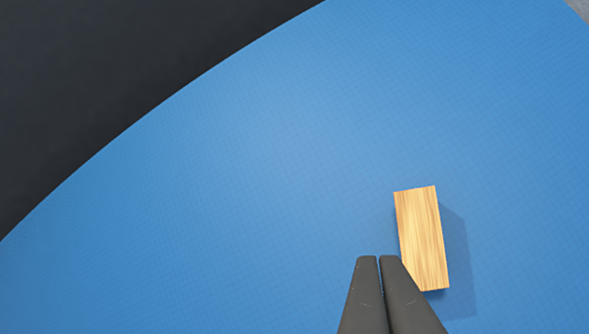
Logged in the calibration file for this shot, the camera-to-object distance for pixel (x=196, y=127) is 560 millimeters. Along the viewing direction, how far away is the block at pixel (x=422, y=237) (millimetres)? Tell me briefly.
The camera is 343 millimeters from the block at pixel (x=422, y=237).
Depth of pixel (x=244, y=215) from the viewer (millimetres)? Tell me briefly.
It's 485 millimeters away.
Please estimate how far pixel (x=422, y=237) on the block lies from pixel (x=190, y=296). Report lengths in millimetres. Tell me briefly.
332 millimeters
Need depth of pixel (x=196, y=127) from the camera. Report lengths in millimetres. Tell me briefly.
That's given as 560 millimeters.
